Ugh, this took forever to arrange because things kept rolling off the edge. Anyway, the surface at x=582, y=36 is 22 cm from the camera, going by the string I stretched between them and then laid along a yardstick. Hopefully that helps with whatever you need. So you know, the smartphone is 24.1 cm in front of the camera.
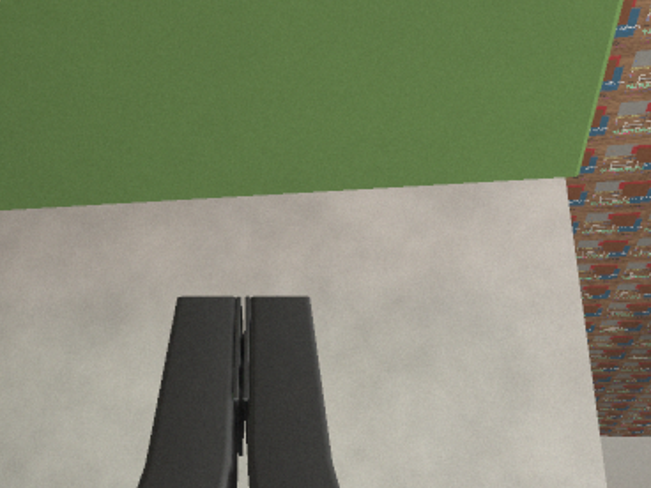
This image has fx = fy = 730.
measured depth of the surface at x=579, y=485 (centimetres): 31.1
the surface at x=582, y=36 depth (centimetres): 22
